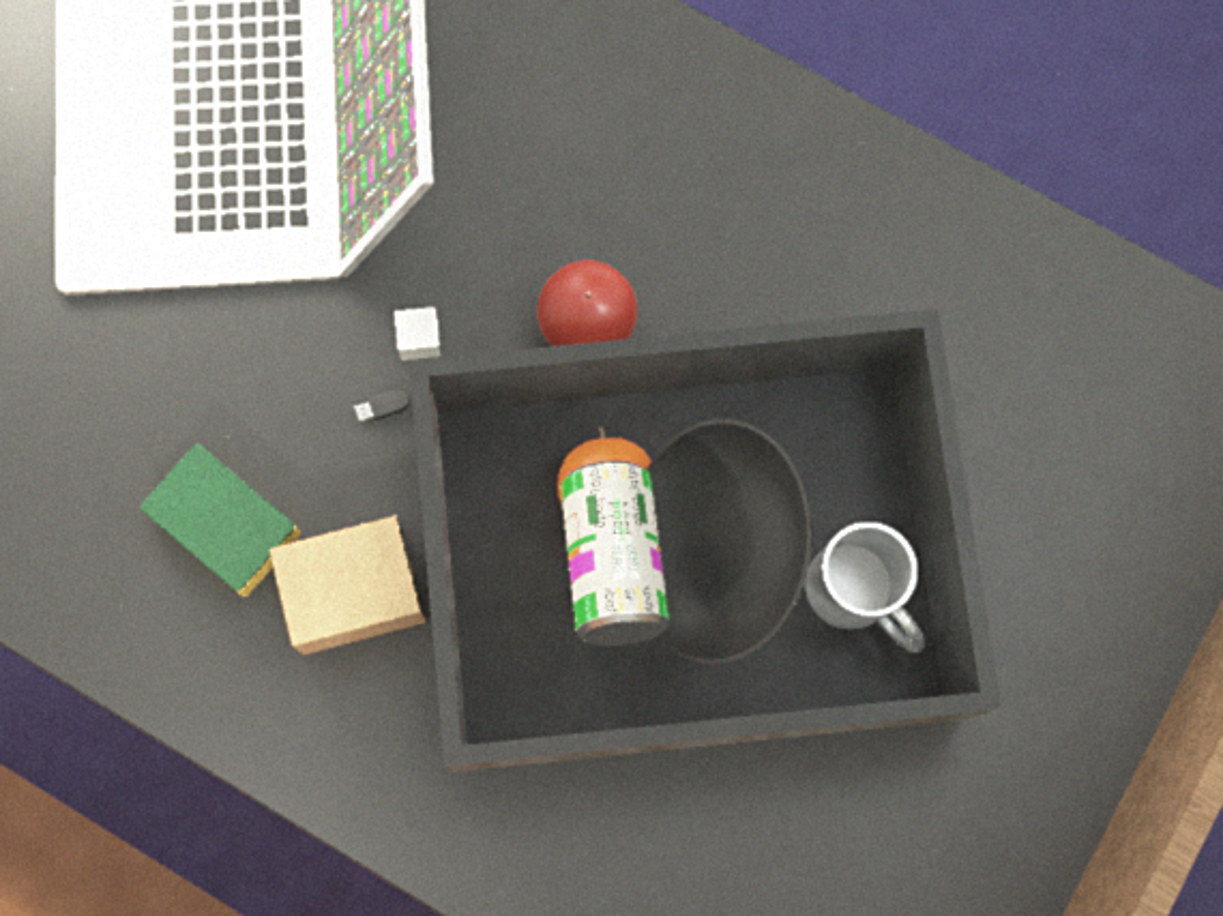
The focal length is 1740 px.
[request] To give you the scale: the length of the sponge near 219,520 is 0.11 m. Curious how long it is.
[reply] 0.11 m.
